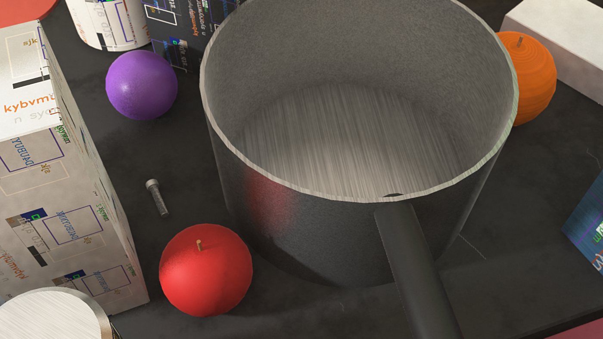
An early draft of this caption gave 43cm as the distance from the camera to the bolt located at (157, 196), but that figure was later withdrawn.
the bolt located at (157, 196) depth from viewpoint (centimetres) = 45.4
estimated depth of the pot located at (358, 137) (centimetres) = 49.2
